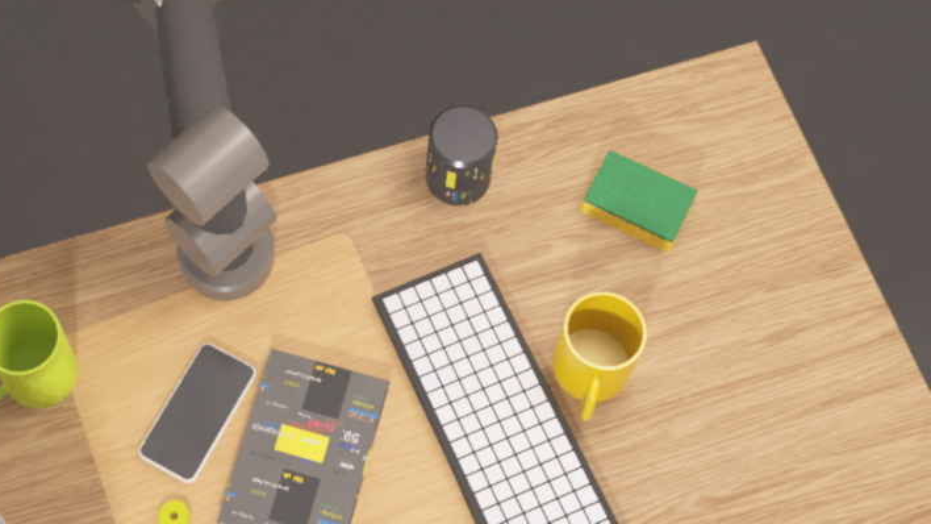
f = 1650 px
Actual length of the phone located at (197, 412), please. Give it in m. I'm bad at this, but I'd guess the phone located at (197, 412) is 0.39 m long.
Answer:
0.14 m
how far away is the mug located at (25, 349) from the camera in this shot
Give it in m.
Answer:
1.77 m
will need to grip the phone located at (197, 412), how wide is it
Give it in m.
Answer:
0.07 m
